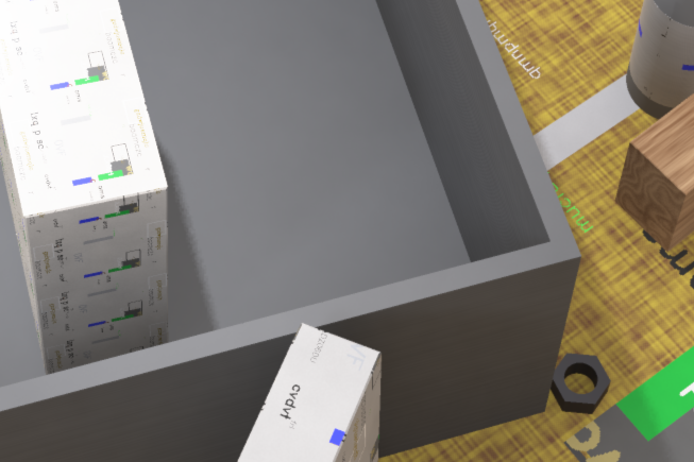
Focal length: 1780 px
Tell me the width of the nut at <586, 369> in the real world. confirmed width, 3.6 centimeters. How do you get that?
Actual size ≈ 3.6 cm (your figure)
No estimate is needed, so the answer is 3.6 cm.
